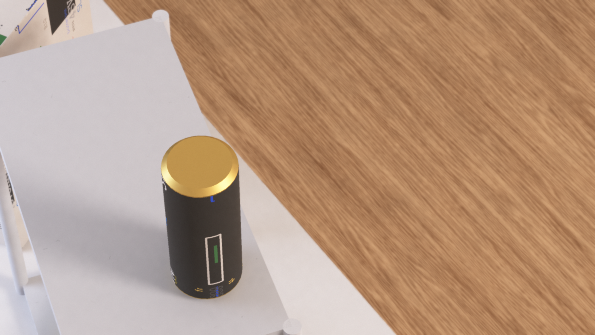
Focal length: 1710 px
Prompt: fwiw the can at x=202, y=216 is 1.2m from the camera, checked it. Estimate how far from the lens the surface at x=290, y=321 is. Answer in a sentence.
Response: That's 1.278m.

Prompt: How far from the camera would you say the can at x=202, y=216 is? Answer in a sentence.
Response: It's 1.2m, as stated.

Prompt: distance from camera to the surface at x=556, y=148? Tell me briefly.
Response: 2.621m from the camera.

